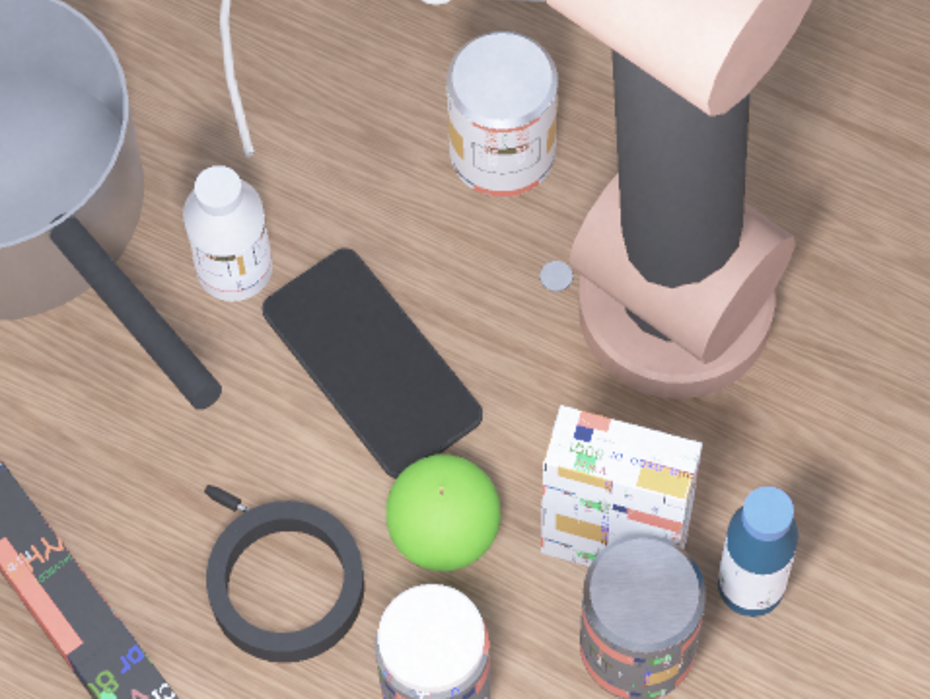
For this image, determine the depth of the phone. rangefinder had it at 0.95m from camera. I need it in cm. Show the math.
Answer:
Distance from the camera ≈ 95.0 cm (your figure)
There's nothing to calculate: the depth is 95.0 cm.
